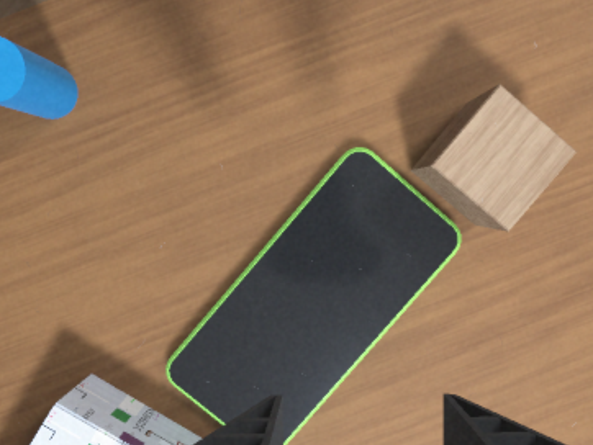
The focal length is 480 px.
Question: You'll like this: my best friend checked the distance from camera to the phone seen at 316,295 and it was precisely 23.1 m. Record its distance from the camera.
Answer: That 23.1 m doesn't fit this picture. I'd estimate 23.1 centimeters.

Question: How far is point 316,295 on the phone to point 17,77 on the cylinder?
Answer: roughly 15.3 centimeters

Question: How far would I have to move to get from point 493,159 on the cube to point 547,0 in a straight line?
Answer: roughly 9.6 centimeters

